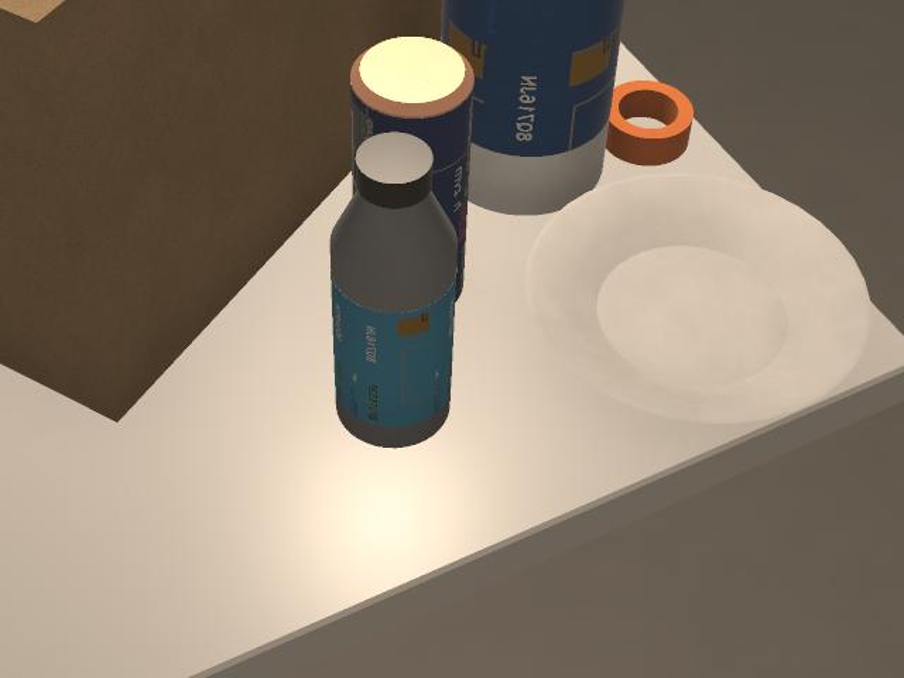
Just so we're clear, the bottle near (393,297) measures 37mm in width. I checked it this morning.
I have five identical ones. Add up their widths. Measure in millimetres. 185mm
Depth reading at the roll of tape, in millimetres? about 627mm
